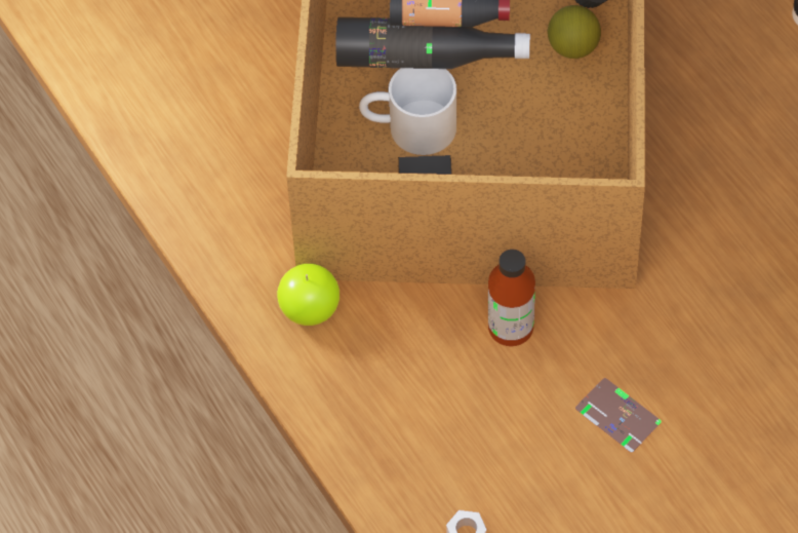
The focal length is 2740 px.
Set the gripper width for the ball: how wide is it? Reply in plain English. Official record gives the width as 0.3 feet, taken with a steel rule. 0.3 feet wide.
